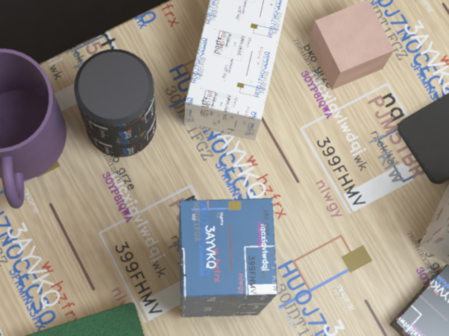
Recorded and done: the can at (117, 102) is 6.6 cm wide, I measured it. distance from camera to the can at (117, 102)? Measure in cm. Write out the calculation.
True size = 6.6 cm (given)
Opposite edges: (78, 106), (154, 100)
Size in the image = √((154 − 78)² + (106 − 100)²) = 76 px
Focal length ≈ 1030 px
Depth = focal length × true size ÷ size in the image = 1030 × 6.6 ÷ 76 = 89.4 cm
